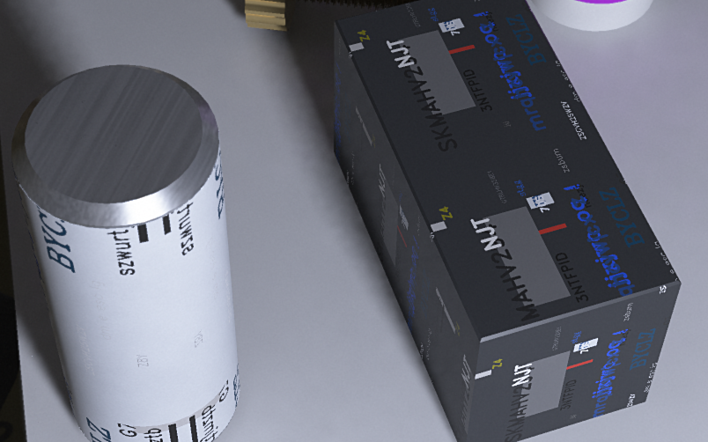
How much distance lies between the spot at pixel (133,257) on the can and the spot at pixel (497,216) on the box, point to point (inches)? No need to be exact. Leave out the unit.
5
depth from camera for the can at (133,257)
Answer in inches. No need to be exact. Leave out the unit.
17
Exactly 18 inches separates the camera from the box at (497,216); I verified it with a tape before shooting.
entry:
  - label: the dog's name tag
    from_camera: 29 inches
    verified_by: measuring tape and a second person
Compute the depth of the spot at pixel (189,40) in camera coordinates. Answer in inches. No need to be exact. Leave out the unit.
23
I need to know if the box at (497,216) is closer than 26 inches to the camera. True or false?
true
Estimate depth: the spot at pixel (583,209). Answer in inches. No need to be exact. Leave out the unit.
18
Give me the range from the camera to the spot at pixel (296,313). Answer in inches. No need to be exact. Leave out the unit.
20
